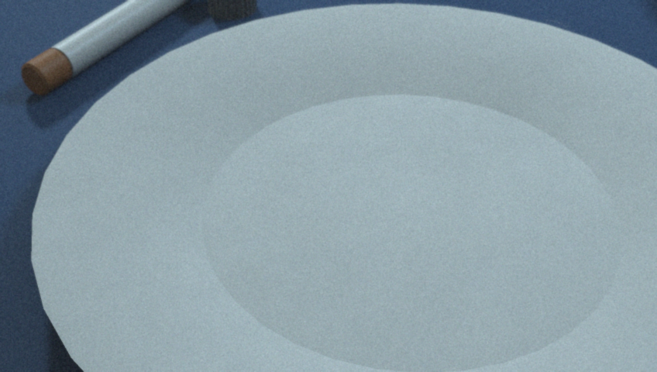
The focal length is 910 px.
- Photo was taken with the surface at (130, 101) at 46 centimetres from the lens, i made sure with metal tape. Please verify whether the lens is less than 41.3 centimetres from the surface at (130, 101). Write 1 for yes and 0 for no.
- 0
